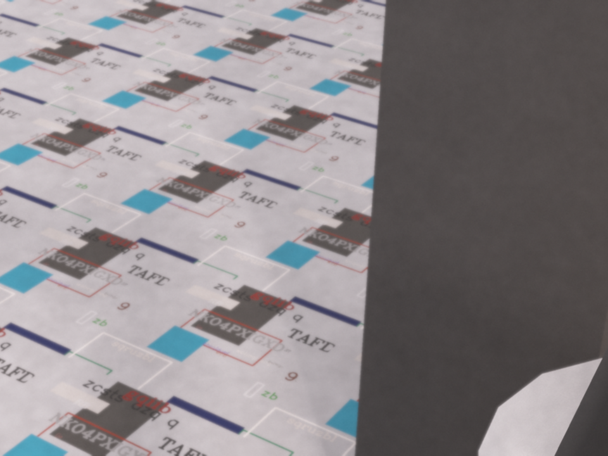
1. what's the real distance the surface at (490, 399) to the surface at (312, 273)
0.85 m
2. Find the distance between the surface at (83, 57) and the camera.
3.14 m
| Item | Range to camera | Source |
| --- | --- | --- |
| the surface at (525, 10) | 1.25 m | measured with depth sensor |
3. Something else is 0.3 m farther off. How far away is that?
1.55 m
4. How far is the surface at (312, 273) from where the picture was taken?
2.3 m
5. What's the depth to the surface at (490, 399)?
1.48 m
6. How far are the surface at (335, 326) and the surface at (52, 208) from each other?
0.67 m
